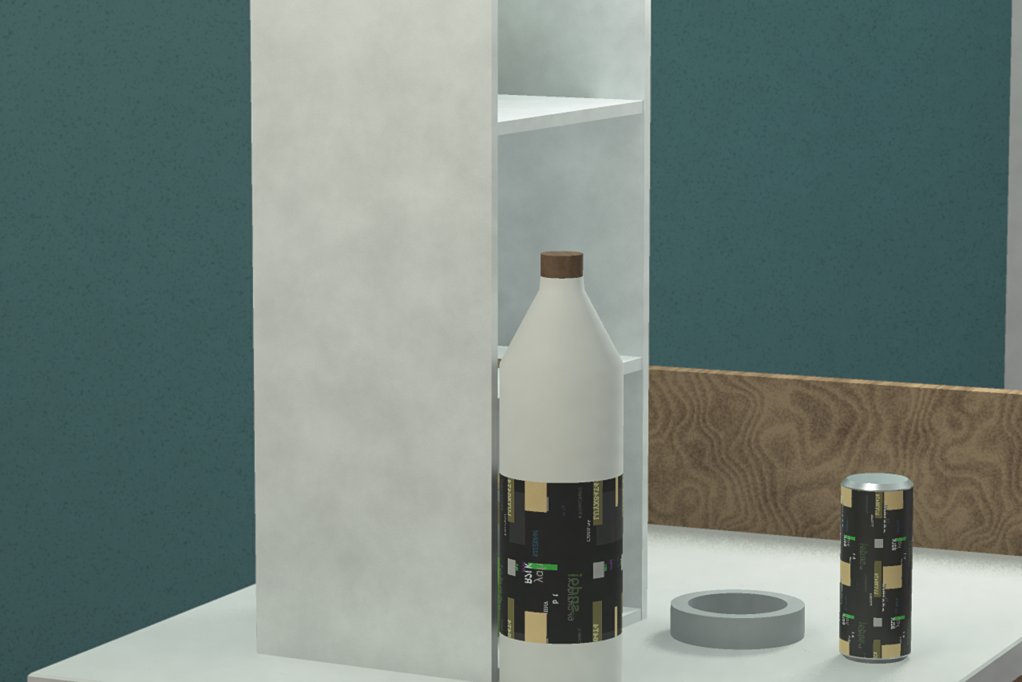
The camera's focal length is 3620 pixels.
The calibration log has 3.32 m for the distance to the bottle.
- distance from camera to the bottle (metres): 3.32
